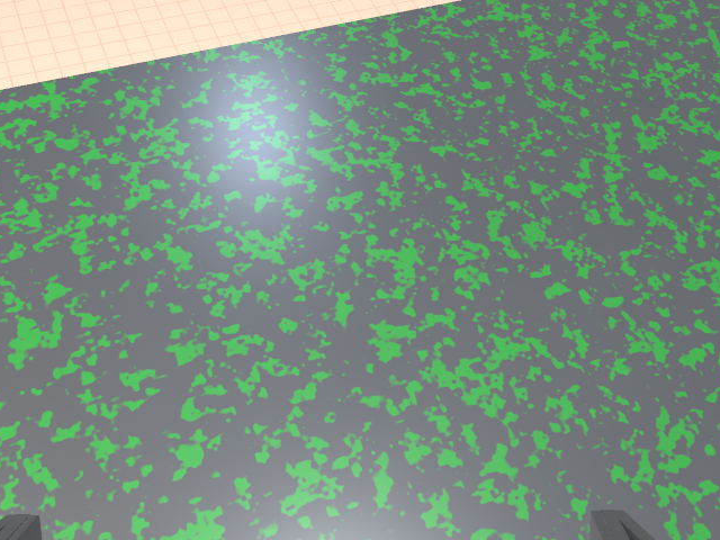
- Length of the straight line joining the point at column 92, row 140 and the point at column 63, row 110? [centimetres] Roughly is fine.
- ~3cm
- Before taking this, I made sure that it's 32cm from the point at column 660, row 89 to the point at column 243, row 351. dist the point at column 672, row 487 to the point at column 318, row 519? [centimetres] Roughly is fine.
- ~16cm
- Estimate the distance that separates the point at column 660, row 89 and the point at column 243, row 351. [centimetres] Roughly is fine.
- 32cm
